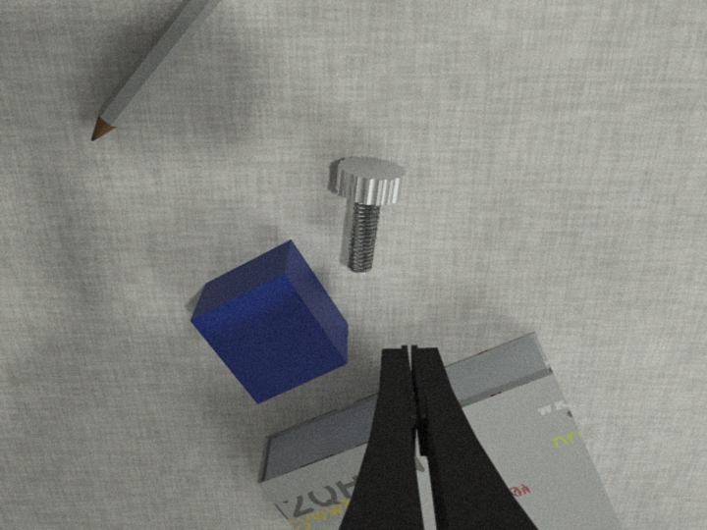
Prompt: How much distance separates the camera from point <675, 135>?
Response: 226 mm

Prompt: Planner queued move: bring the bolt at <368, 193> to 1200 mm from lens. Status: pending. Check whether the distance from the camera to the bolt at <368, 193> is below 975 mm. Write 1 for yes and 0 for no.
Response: 1

